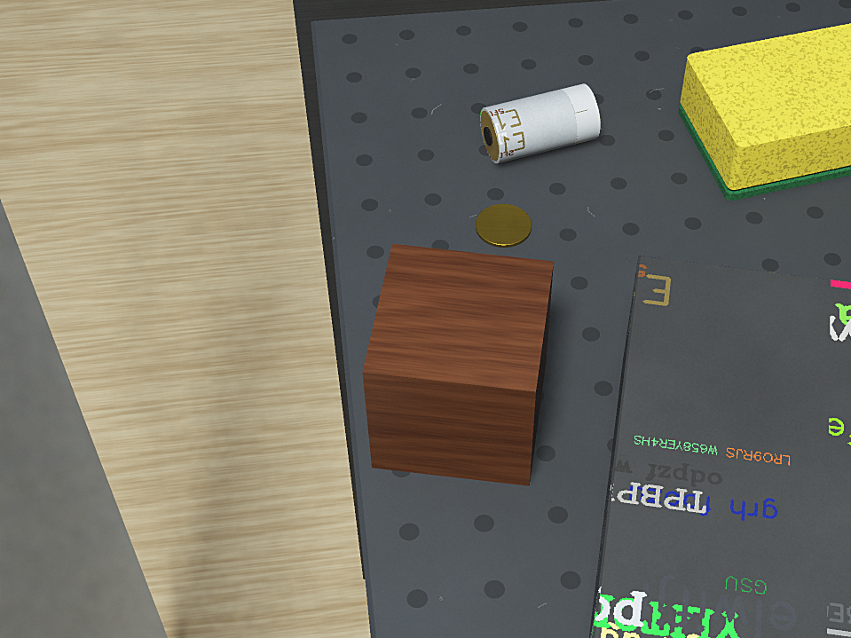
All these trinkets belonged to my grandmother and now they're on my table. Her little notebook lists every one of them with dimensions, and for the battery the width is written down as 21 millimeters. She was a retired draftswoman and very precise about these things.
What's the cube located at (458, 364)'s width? around 53 millimeters
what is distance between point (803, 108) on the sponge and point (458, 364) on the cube around 189 millimeters
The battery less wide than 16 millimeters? no
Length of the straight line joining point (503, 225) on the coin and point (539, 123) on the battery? around 43 millimeters
